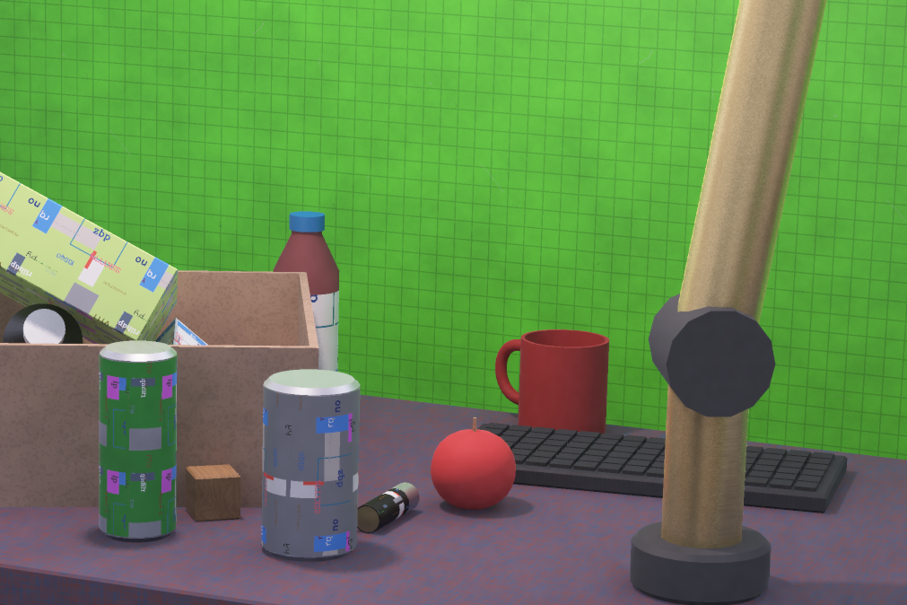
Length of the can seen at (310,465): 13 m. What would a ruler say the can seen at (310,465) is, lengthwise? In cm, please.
Roughly 13 cm. The 13 m figure must have the wrong number or unit.

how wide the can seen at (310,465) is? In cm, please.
7 cm

